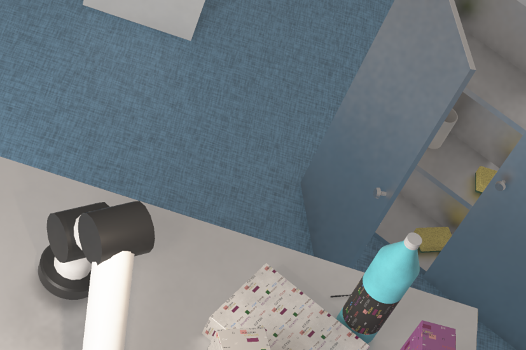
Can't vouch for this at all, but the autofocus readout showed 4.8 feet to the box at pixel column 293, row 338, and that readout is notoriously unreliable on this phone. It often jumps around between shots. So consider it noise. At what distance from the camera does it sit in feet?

7.8

